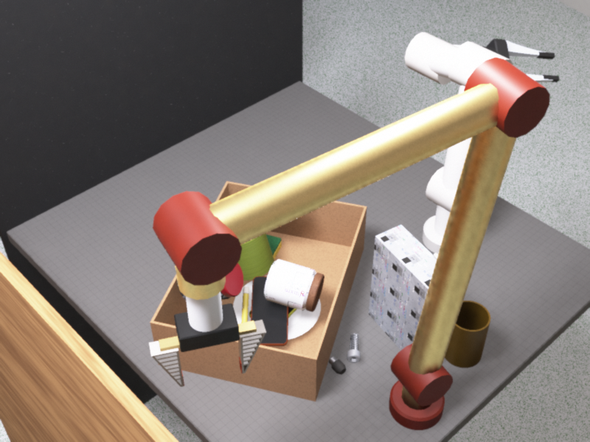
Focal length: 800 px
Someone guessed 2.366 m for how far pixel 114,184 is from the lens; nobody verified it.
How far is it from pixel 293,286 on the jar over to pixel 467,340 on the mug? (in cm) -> 32.4
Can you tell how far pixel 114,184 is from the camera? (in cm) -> 185.2
